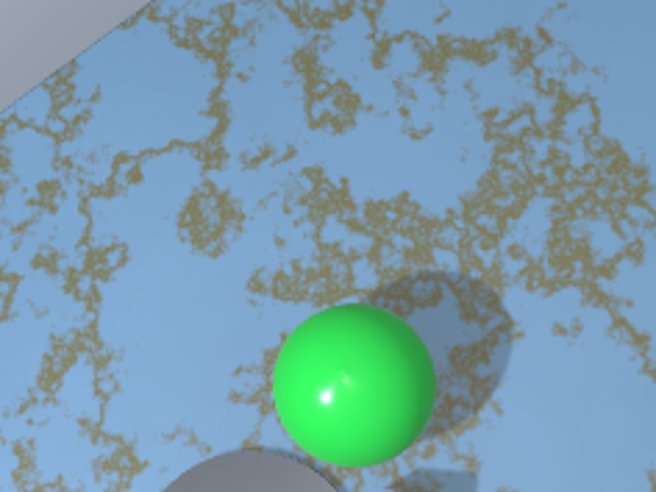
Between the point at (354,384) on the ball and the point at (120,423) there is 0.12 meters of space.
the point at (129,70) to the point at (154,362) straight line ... 0.13 meters
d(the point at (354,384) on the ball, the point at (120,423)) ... 0.12 meters
